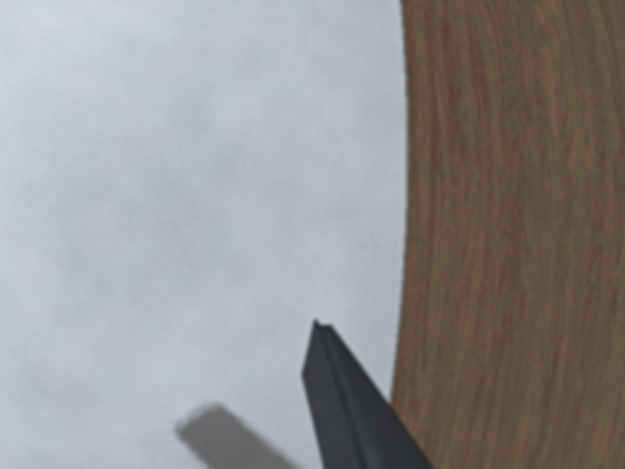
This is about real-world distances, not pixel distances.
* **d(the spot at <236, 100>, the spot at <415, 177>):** 0.878 m
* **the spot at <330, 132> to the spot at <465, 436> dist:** 1.071 m
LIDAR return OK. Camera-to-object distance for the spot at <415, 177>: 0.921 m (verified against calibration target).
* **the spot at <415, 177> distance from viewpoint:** 0.921 m
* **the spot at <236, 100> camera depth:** 0.132 m
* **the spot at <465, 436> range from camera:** 0.972 m
